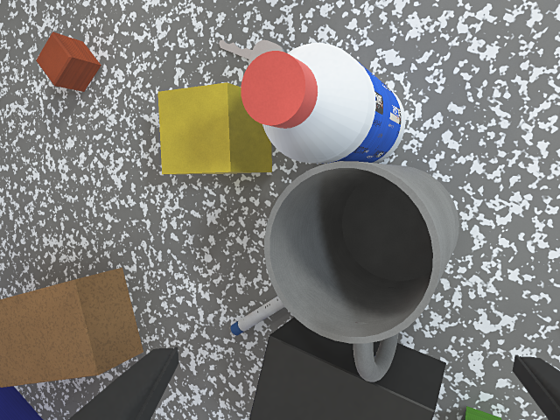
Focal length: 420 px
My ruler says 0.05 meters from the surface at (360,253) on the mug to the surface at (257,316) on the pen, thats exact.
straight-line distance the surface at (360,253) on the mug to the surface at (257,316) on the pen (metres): 0.05
